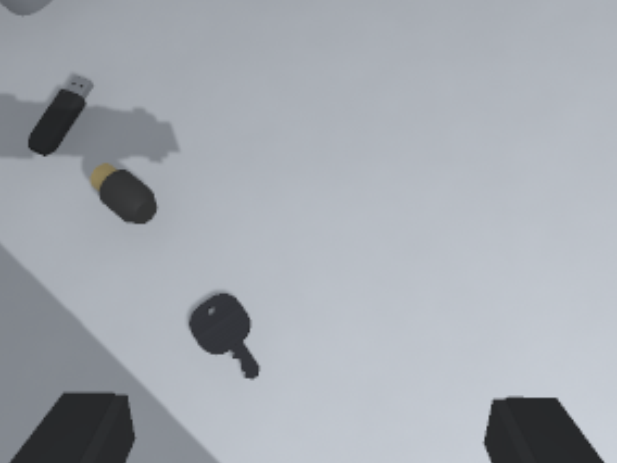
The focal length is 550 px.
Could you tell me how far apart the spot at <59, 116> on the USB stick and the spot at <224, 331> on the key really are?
about 16.5 centimeters
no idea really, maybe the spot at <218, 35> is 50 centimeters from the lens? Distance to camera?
about 34.9 centimeters
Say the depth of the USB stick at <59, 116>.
about 32.8 centimeters
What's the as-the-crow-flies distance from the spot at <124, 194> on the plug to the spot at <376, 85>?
about 14.6 centimeters
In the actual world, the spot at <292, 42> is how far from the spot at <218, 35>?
about 4.6 centimeters
